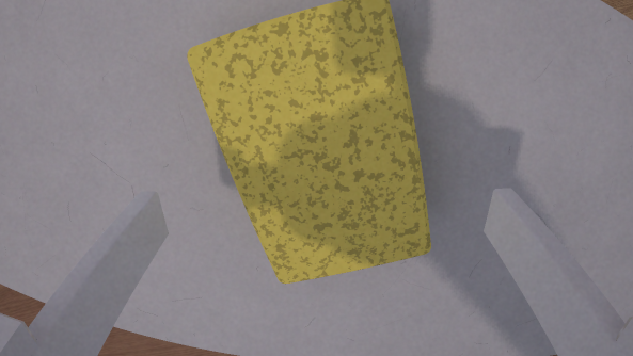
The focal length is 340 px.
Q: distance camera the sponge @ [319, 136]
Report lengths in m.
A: Roughly 0.121 meters
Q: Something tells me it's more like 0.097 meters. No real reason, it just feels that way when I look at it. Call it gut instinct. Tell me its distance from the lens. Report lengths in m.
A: Roughly 0.121 meters
